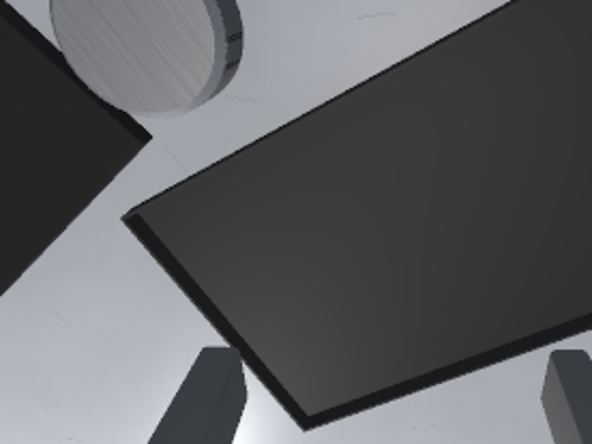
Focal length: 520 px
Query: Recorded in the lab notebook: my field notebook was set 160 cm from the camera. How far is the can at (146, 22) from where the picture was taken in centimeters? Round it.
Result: 27 cm.
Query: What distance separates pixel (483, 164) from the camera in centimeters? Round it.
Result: 29 cm.
